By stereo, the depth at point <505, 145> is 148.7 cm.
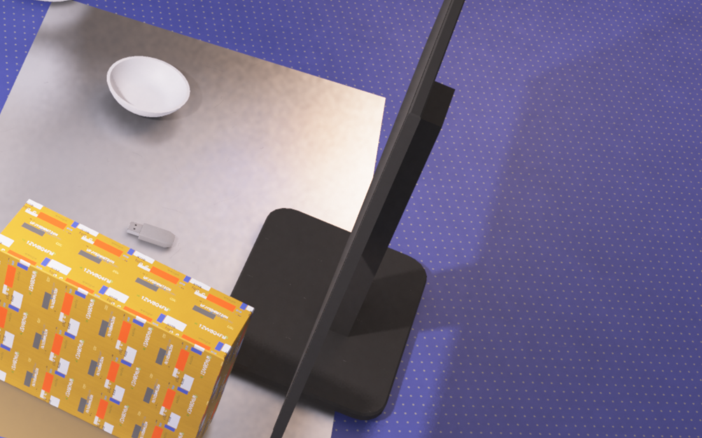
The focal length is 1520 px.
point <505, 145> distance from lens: 148.7 cm
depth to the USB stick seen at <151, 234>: 125.6 cm
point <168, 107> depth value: 137.3 cm
